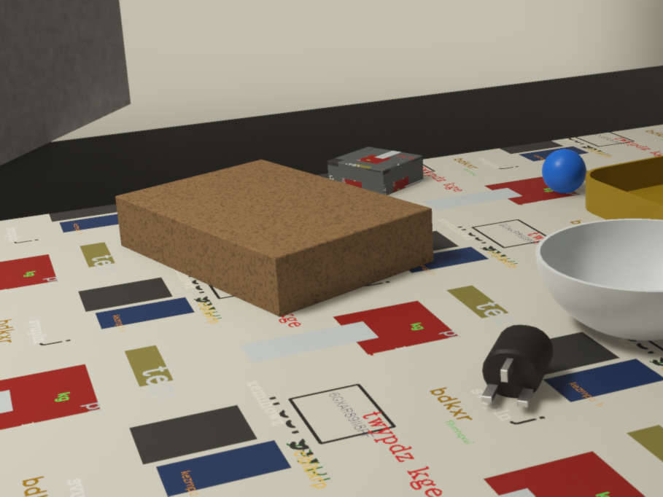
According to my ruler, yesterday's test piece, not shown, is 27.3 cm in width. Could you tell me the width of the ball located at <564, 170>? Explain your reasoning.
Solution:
Depth: about 107.6 cm
Edges: (542, 171), (586, 171)
Size in pixels = 586 - 542 = 44 px
Focal length: about 1120 px
True size = depth * size in pixels / focal length = 107.6 * 44 / 1120 = 4.2 cm
